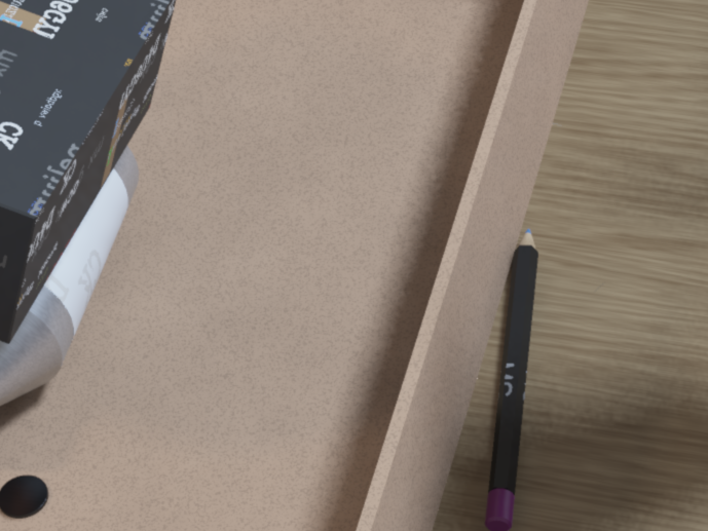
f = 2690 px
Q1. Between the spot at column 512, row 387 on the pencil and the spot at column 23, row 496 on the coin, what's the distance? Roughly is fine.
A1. 0.19 meters

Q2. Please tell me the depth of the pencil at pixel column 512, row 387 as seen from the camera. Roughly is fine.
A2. 1.04 meters

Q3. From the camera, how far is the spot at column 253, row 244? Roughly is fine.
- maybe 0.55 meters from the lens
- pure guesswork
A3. 1.12 meters

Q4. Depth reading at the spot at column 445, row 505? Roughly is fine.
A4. 1.02 meters

